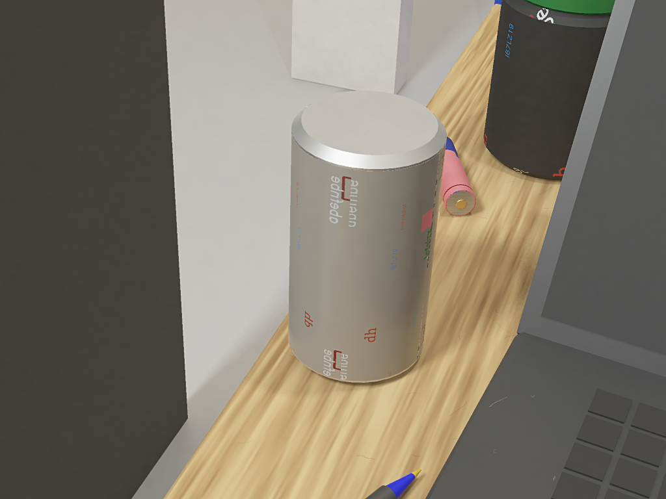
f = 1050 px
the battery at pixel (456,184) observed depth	607 millimeters
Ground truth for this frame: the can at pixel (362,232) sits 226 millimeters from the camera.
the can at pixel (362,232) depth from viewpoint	226 millimeters
